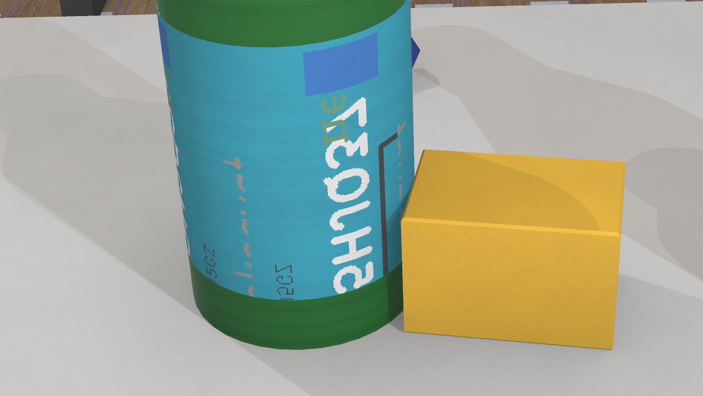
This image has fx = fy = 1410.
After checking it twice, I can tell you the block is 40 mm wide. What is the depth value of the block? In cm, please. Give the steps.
Actual size = 4.0 cm (as stated)
Edge pixels: (402, 241), (619, 255)
Size in the image = √((619 - 402)² + (255 - 241)²) = 217 px
Distance = focal length · actual size / size in the image = 1410 · 4.0 / 217 = 26.0 cm
